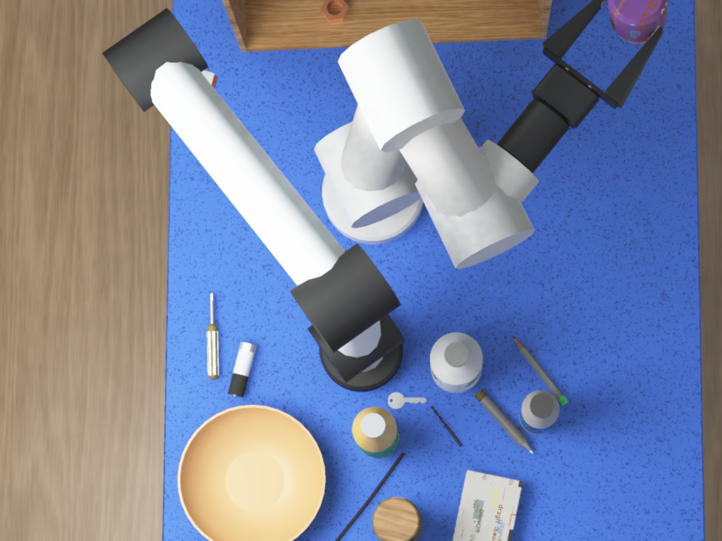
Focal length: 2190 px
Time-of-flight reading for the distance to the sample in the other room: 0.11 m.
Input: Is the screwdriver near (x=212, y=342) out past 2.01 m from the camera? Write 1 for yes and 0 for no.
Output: 1
